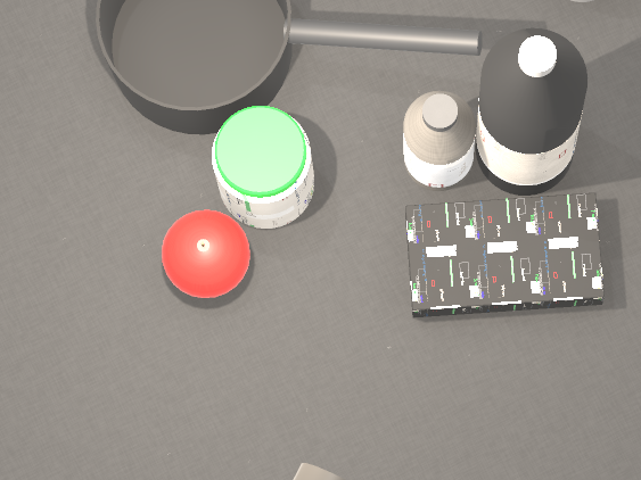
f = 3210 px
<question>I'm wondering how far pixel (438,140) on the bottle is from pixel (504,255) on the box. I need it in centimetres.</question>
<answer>14</answer>
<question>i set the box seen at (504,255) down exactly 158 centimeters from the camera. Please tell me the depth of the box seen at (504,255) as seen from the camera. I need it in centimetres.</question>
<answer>158</answer>
